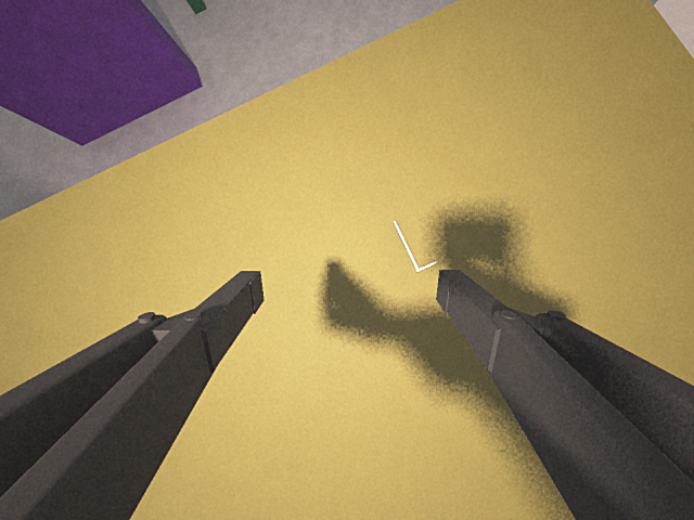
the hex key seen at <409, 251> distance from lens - 24 centimeters
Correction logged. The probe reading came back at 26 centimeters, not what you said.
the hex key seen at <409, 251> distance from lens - 26 centimeters
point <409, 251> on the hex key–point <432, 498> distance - 22 centimeters
